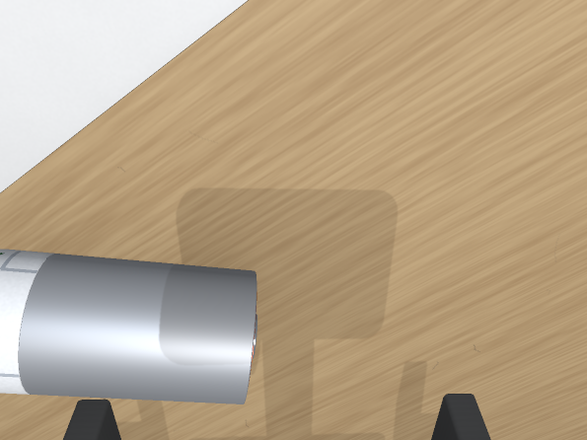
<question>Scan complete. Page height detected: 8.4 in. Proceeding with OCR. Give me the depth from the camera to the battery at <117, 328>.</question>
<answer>4.2 in</answer>
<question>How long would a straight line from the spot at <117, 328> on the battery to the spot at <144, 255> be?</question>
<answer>1.1 in</answer>
